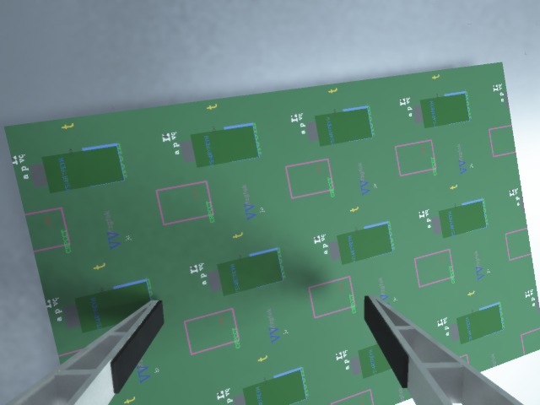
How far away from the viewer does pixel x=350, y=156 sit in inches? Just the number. 5.7
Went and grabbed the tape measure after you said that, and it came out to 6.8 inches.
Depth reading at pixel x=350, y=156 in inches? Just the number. 6.8
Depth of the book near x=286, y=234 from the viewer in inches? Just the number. 6.5
